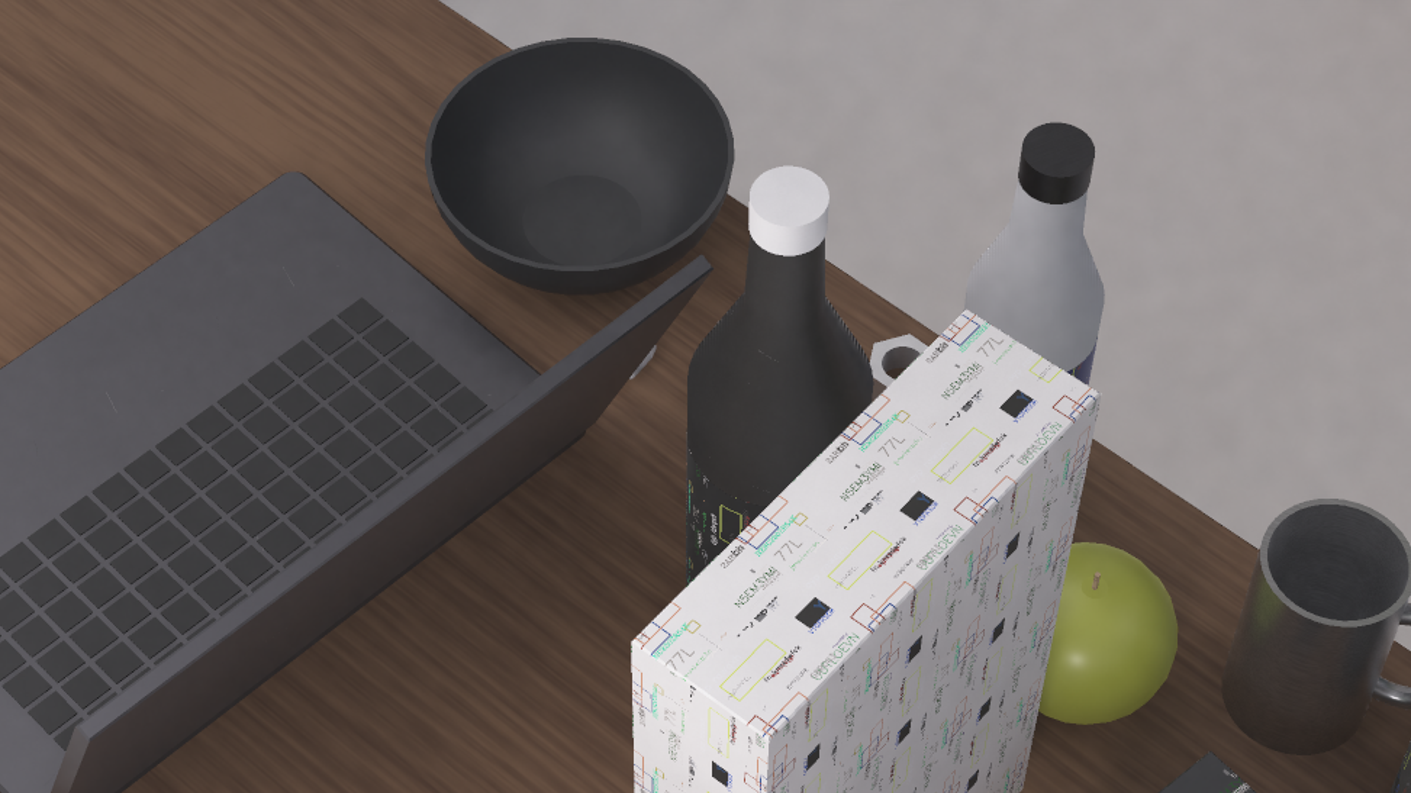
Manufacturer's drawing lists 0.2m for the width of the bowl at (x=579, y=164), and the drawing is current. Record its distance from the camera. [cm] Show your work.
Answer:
Real size = 20.0 cm (as stated)
Opposite edges: (425, 166), (733, 166)
Apparent size = 733 - 425 = 308 px
Focal length: about 2950 px
Distance = focal length * real size / apparent size = 2950 * 20.0 / 308 = 191.6 cm
